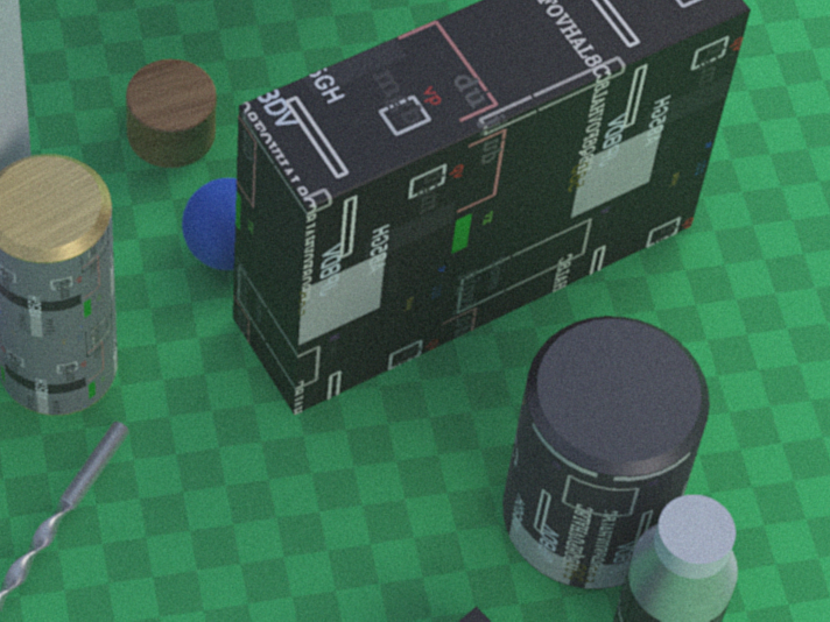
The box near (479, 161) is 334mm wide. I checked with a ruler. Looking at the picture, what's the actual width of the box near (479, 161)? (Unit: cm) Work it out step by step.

Actual size ≈ 33.4 cm (your figure)
So the width is 33.4 cm.
